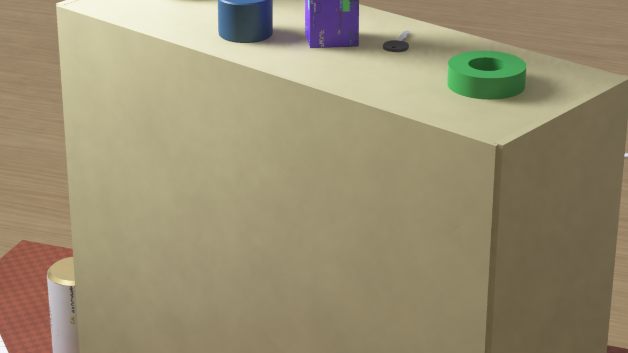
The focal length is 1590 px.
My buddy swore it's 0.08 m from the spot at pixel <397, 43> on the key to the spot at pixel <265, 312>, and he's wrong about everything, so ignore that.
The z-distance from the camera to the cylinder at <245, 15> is 1.44 m.
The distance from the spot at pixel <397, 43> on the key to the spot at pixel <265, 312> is 0.28 m.
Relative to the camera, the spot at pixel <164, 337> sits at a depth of 1.6 m.
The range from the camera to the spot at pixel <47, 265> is 2.03 m.
